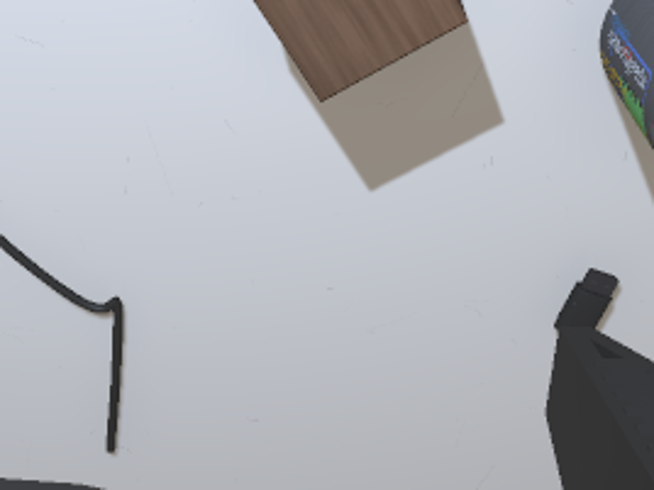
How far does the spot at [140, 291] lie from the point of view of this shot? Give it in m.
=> 0.458
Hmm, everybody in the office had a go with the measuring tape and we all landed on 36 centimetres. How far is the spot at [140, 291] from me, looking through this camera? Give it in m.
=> 0.36
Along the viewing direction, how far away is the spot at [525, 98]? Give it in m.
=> 0.318
